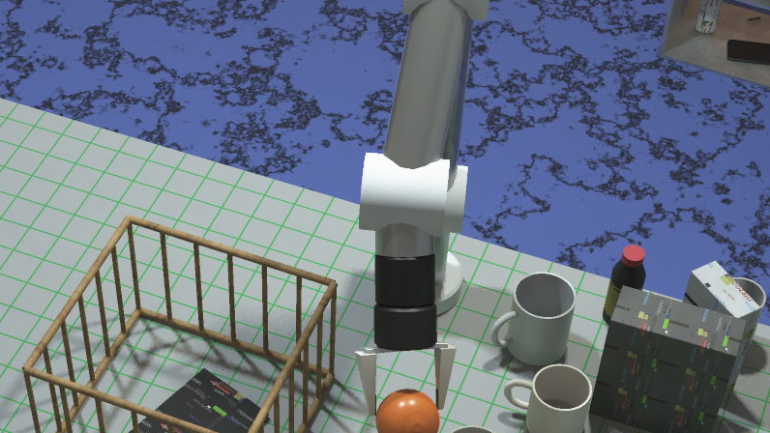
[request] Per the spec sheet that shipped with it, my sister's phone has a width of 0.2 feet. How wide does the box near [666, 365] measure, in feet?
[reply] 0.5
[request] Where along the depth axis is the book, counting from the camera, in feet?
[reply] 7.3
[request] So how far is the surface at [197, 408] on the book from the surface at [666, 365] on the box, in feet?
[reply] 2.1
